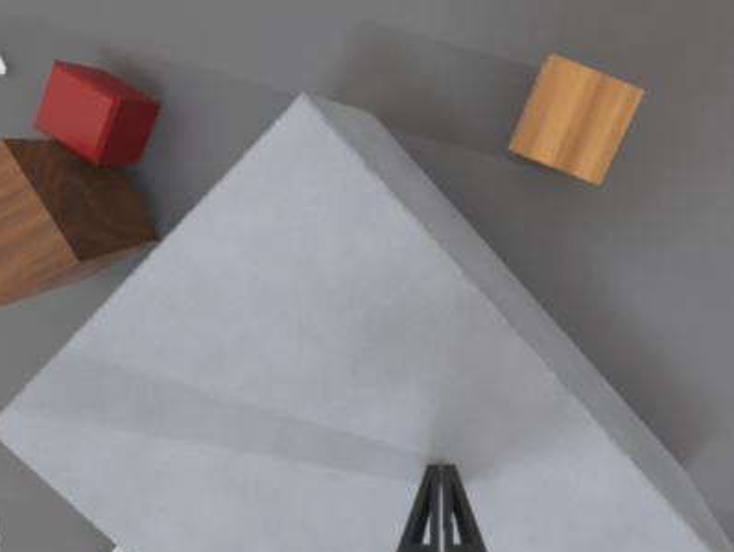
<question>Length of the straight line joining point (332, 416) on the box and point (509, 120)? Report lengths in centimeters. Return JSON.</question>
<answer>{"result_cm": 11.2}</answer>
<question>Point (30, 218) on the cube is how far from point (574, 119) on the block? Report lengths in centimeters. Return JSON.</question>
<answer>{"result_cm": 16.7}</answer>
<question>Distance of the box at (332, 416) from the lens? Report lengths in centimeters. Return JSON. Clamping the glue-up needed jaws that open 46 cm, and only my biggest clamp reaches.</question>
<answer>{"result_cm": 13}</answer>
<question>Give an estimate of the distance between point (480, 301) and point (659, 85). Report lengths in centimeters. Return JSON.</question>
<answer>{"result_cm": 10.6}</answer>
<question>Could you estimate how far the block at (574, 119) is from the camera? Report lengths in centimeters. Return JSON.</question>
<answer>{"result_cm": 13.8}</answer>
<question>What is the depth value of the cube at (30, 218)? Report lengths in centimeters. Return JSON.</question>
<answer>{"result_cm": 17}</answer>
